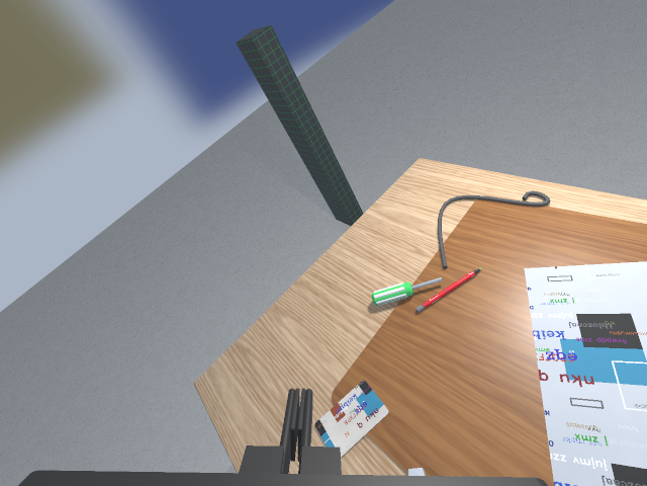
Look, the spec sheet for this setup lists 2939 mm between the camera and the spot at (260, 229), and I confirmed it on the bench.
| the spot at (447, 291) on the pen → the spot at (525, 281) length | 113 mm |
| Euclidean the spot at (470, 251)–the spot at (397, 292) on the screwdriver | 149 mm |
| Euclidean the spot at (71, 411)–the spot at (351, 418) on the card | 2797 mm |
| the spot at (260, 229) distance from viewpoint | 2939 mm |
